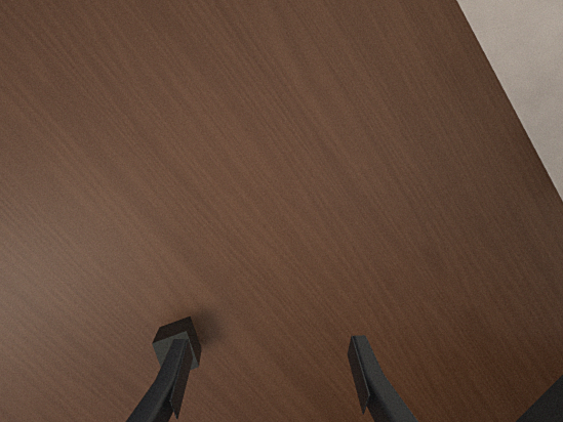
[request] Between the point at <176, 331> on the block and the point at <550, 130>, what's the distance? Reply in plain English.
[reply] That's roughly 50.8 centimetres.
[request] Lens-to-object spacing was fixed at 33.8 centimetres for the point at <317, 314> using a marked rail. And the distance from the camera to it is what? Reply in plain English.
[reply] It's 33.8 centimetres away.
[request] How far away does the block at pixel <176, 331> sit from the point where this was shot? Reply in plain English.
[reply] 28.2 centimetres.
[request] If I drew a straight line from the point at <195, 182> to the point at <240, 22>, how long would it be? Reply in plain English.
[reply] Straight line: 18 centimetres.
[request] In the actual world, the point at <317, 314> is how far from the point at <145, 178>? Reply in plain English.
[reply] I get 25.6 centimetres.
